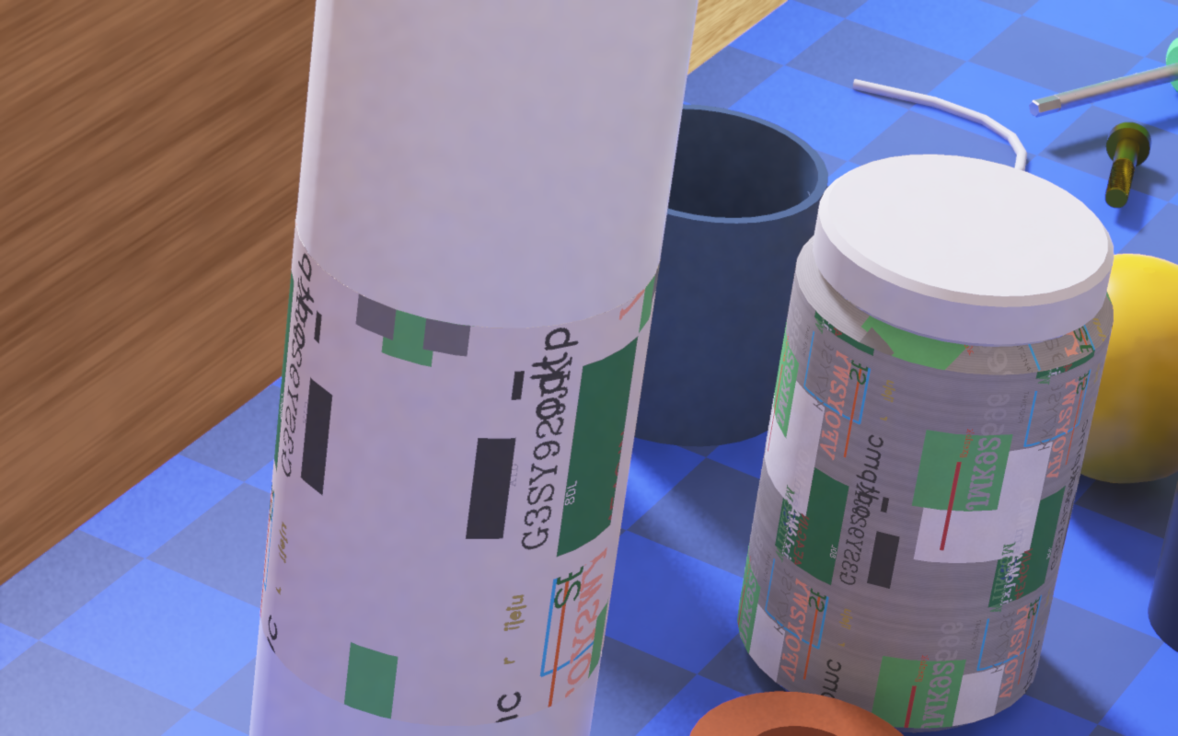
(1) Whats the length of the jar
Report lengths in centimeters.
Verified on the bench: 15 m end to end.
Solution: 15 m can't be right. It looks like about 14.9 centimetres.
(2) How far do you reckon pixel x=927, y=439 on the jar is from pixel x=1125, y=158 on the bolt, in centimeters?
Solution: 35.7 centimetres.
